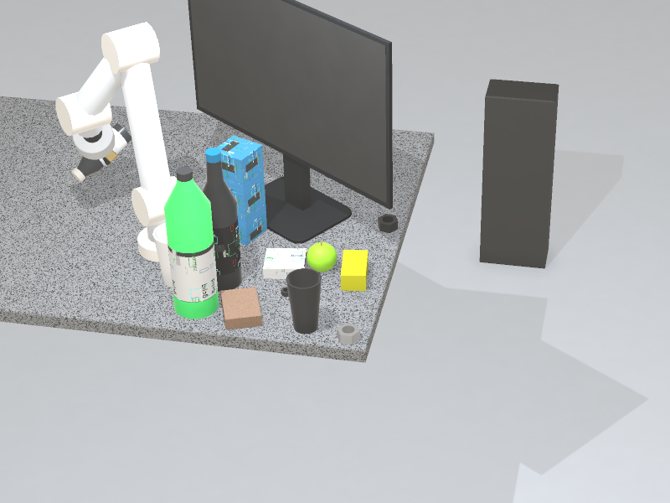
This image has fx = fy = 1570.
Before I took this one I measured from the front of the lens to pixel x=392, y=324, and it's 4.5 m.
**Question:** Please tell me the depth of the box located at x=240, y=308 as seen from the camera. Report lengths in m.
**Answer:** About 3 m.

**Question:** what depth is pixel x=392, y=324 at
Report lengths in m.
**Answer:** 4.5 m.

